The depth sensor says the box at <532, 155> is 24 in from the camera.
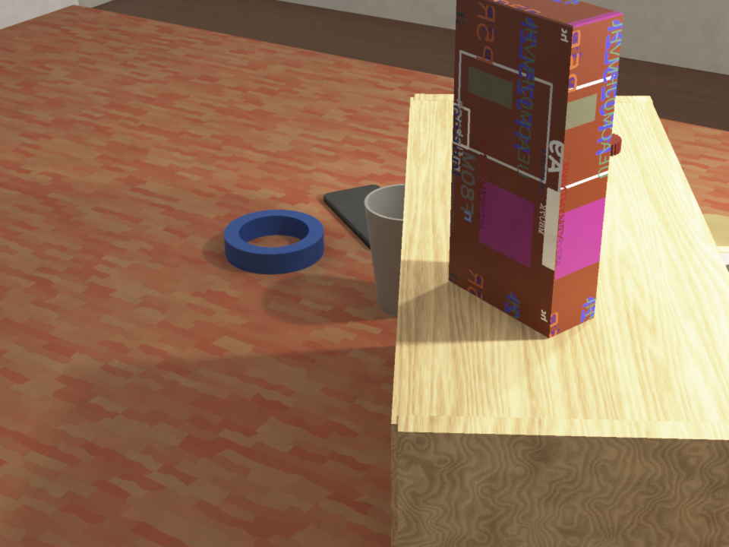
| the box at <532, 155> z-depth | 24 in. |
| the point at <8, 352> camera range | 43 in. |
